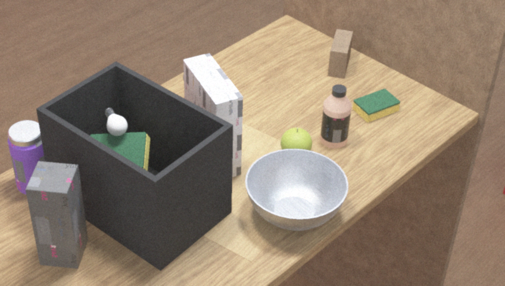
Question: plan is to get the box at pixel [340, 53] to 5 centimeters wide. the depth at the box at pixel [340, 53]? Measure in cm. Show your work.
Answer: Real size ≈ 4.7 cm
Edge pixels: (330, 52), (350, 55)
Apparent size = √((350 - 330)² + (55 - 52)²) = 20 px
Focal length ≈ 870 px
Depth = focal length · real size / apparent size = 870 · 4.7 / 20 = 204.4 cm
